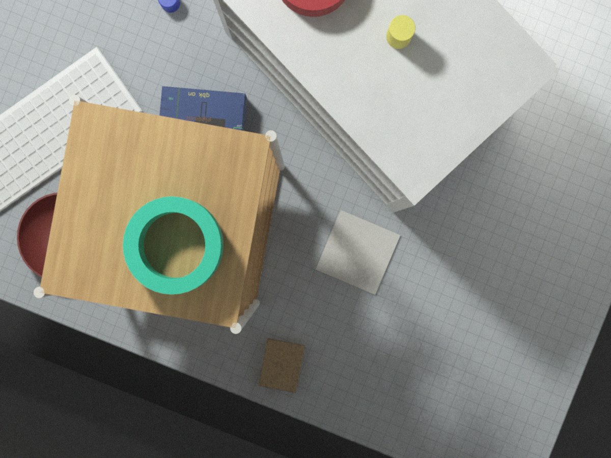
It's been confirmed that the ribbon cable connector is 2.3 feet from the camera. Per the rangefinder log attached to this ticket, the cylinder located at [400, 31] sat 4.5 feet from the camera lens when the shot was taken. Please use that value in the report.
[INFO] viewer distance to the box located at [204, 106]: 5.6 feet
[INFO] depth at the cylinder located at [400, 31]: 4.5 feet
